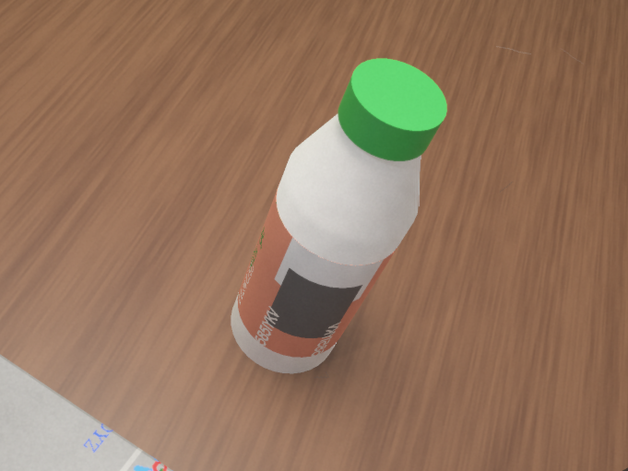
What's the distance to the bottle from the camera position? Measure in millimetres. Roughly 227 millimetres.
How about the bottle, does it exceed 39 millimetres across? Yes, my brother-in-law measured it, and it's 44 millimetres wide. Yes.
